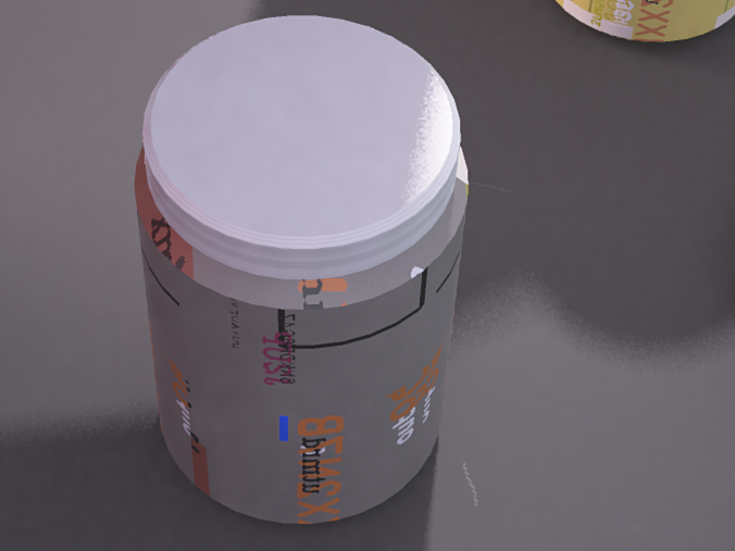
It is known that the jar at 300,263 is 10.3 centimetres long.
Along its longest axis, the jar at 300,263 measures 10.3 centimetres.
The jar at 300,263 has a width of 5.9 centimetres.
